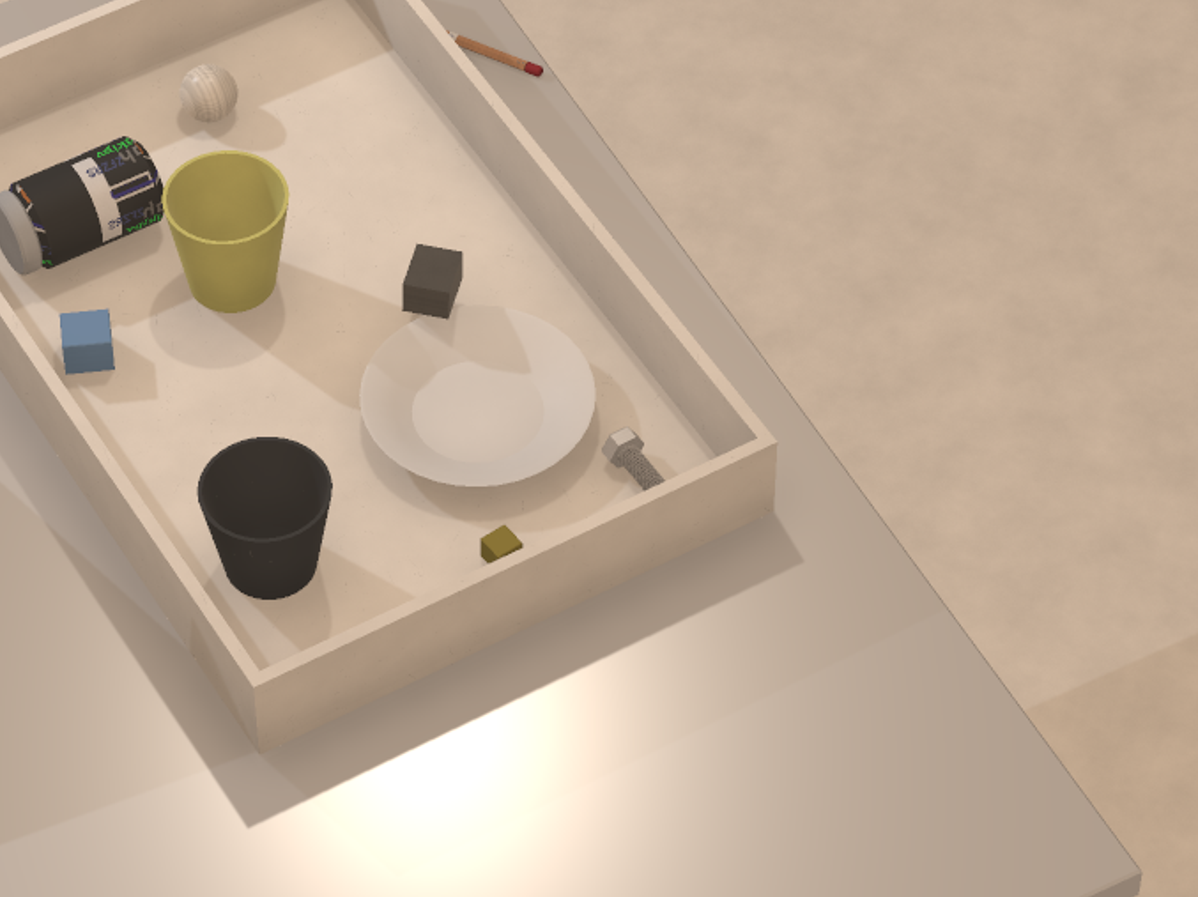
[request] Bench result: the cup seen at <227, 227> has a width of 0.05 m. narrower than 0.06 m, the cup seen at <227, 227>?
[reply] Yes.
